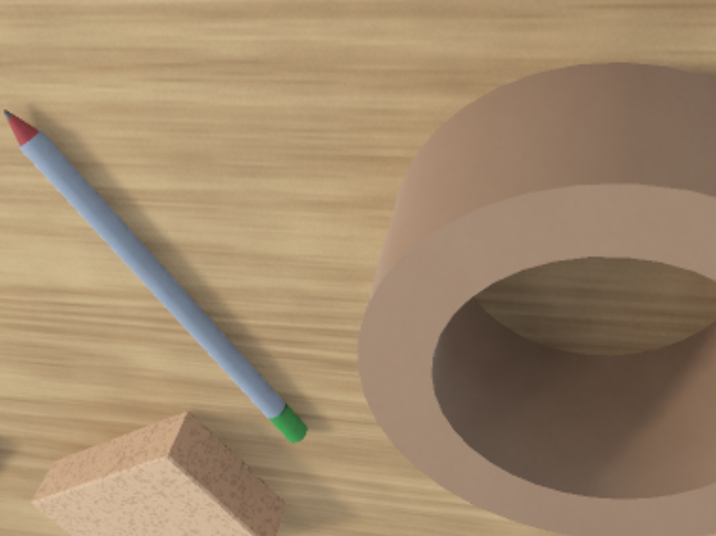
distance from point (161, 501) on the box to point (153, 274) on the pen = 9.6 cm
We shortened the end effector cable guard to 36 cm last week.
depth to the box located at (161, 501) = 30.8 cm
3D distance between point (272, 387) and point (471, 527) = 9.2 cm
